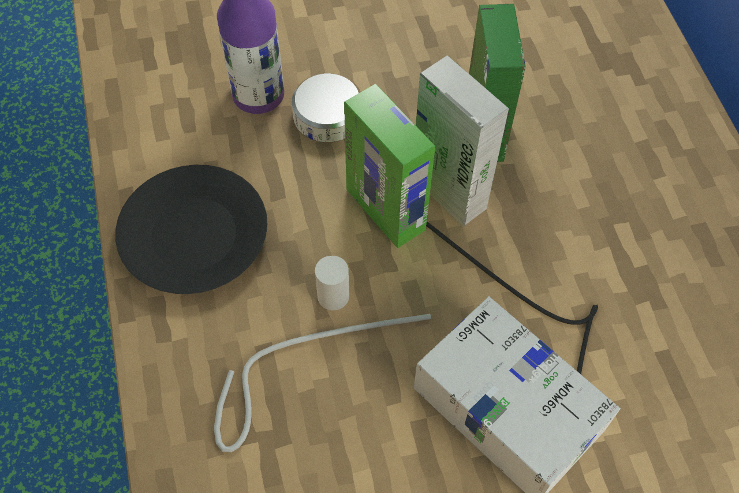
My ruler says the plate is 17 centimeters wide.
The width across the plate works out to 17 centimeters.
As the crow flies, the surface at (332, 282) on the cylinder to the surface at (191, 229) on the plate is 20 centimeters.
